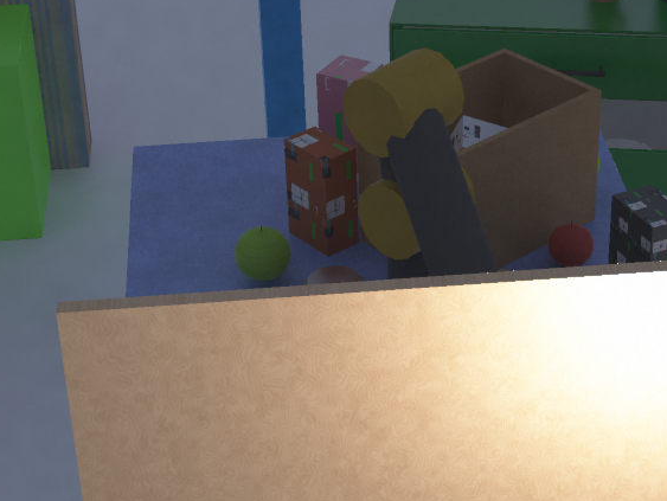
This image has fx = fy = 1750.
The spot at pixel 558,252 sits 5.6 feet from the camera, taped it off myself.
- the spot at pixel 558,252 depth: 5.6 feet
